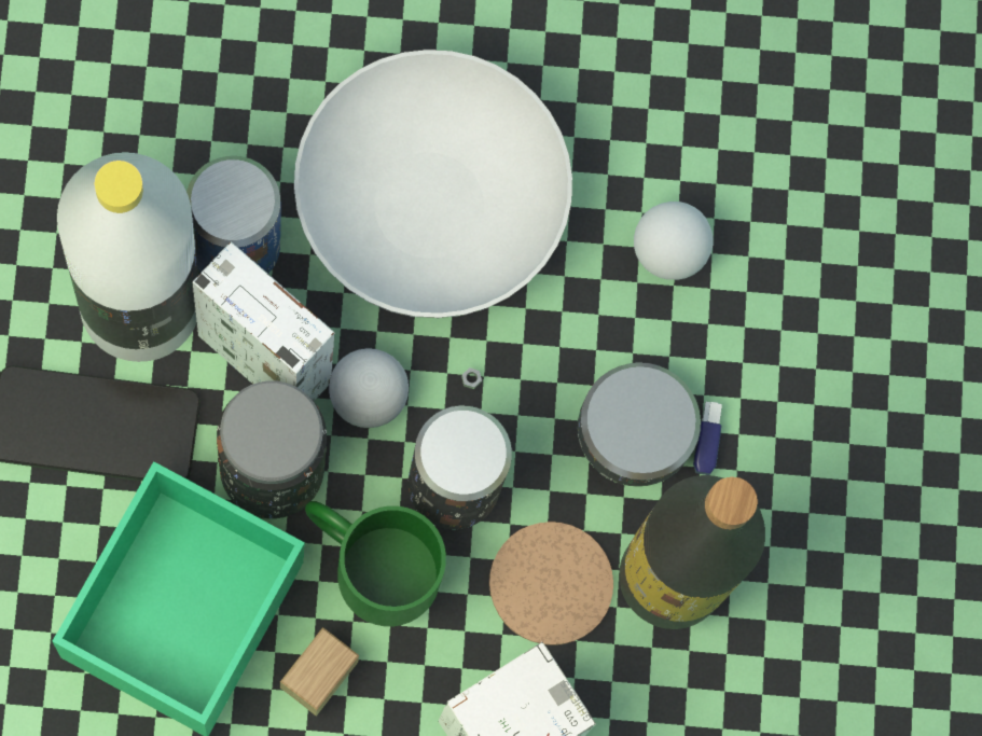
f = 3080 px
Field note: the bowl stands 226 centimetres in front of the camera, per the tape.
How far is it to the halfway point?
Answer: 113 centimetres
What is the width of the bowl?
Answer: ~20 centimetres
